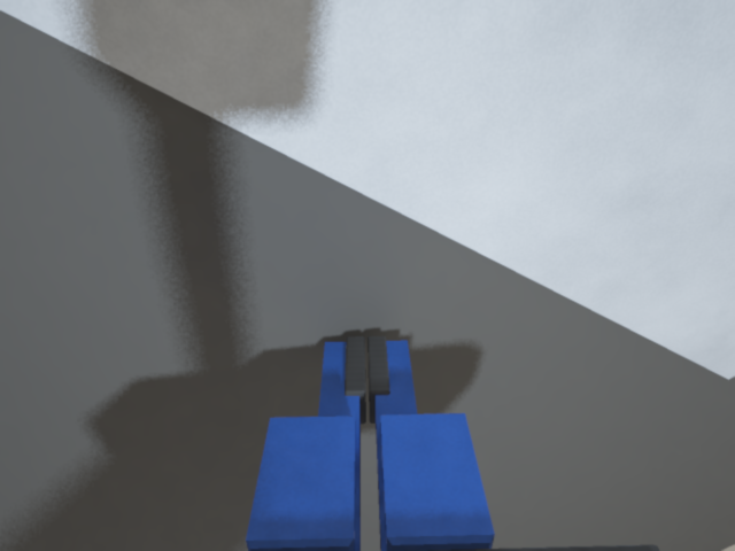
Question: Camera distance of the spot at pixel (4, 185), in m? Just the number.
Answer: 0.102

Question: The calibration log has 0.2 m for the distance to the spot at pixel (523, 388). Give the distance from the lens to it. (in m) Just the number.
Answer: 0.2

